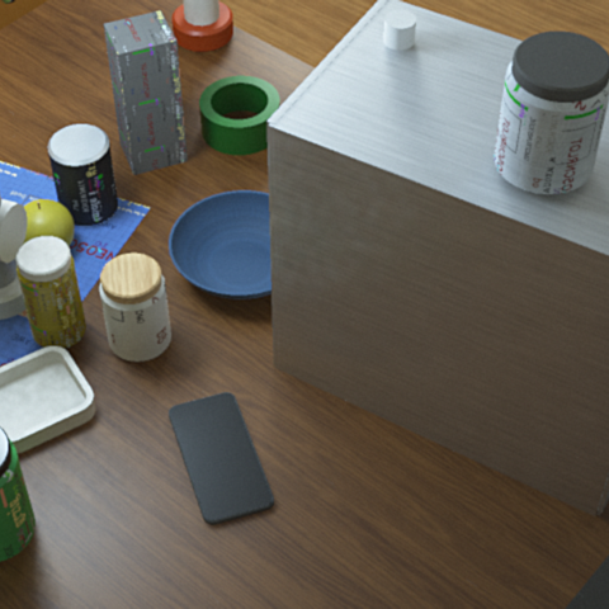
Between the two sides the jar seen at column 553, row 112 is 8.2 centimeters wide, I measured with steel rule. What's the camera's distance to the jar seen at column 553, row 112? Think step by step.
Physical span = 8.2 cm (as stated)
Opposite edges: (503, 102), (602, 122)
Span in pixels = √((602 − 503)² + (122 − 102)²) = 101 px
Focal length ≈ 1300 px
Distance from the camera = focal length × physical span ÷ span in pixels = 1300 × 8.2 ÷ 101 = 105.5 cm
